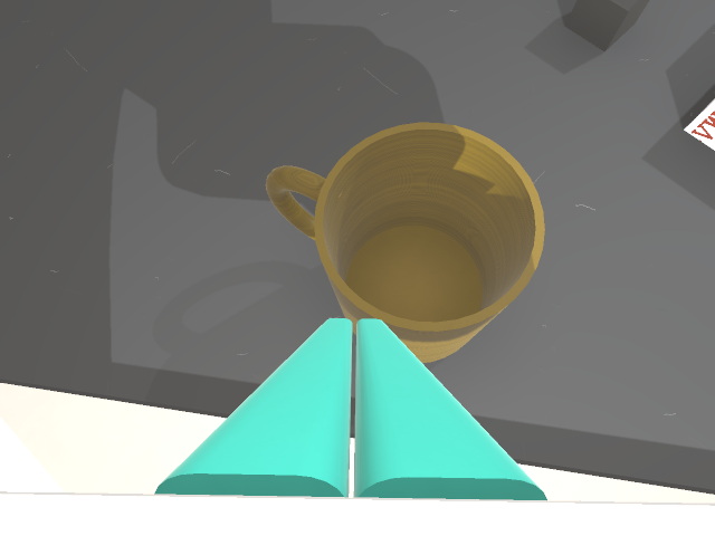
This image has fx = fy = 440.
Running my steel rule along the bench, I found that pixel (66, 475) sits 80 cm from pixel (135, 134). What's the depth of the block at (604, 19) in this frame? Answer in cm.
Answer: Approximately 23.1 centimeters
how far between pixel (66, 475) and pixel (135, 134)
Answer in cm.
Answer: 80 centimeters
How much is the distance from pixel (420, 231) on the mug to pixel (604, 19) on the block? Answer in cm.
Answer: Approximately 15.2 centimeters
